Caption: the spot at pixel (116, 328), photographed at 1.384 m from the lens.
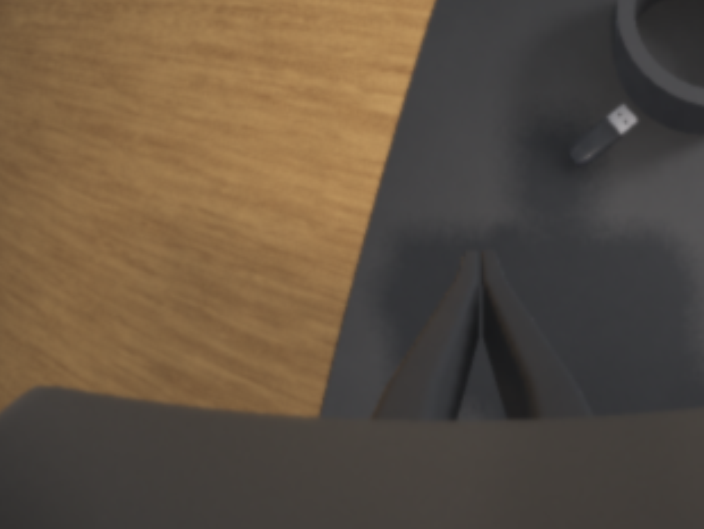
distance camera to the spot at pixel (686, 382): 0.229 m
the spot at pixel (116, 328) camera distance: 1.384 m
